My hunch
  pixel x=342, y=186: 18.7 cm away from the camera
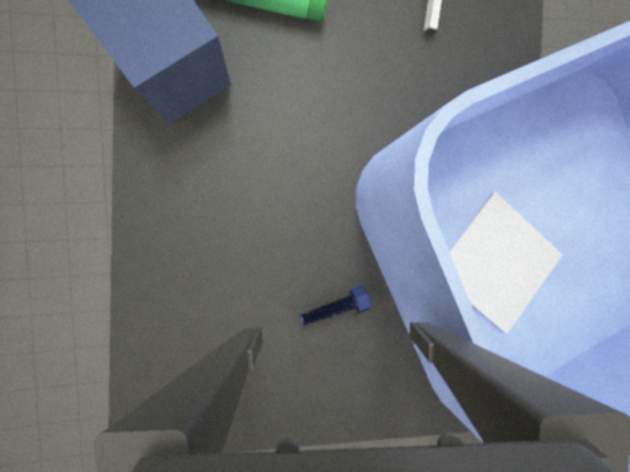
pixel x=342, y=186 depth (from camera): 19.8 cm
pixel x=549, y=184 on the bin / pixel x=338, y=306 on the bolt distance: 18.6 cm
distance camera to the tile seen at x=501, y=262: 21.1 cm
